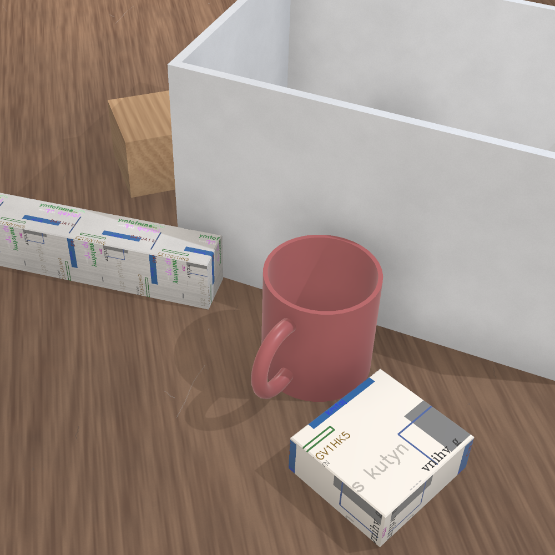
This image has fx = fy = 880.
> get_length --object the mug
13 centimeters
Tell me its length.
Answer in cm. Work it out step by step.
True size ≈ 13.0 cm, as given
Answer: 13.0 cm
